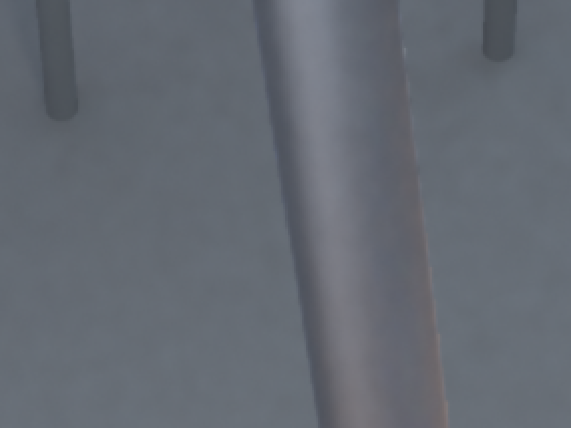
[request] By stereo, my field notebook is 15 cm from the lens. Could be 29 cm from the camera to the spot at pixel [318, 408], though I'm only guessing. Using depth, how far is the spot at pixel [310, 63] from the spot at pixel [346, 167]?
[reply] around 6 cm
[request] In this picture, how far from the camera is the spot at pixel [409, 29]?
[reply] around 355 cm
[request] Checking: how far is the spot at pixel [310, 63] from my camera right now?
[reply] around 159 cm
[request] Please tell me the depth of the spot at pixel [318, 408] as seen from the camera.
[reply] around 177 cm
